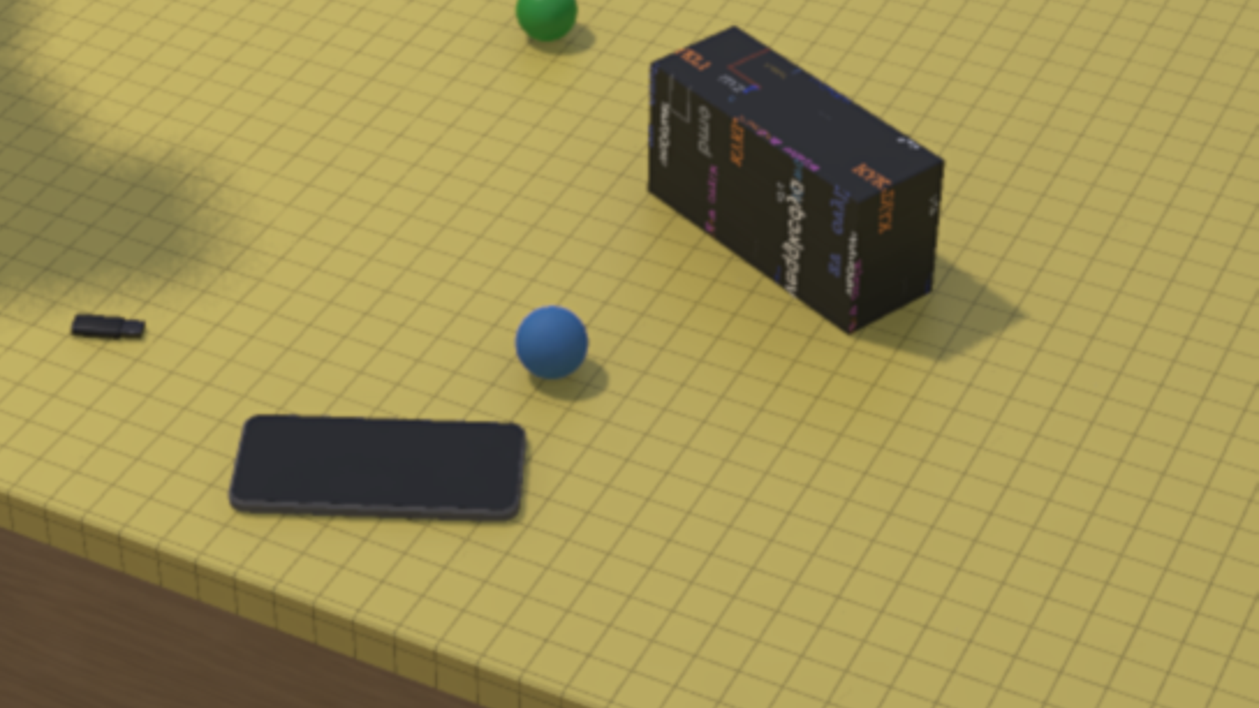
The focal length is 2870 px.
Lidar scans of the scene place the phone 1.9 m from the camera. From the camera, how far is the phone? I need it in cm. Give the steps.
Depth = 190.0 cm (from the question)
So the depth is 190.0 cm.
